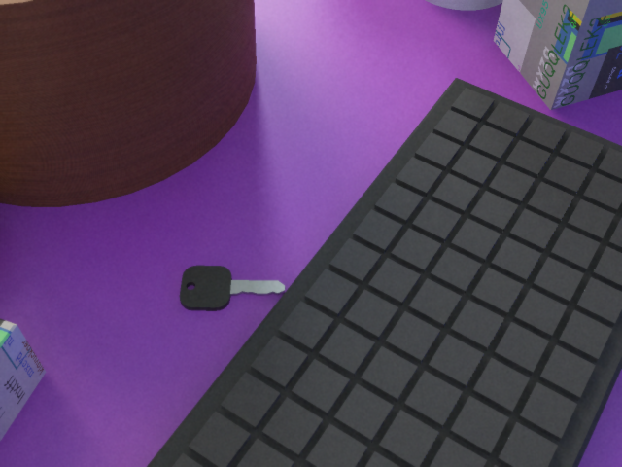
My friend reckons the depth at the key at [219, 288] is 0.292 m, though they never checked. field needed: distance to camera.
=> 0.326 m.
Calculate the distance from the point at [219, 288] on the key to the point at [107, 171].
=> My estimate is 0.077 m.
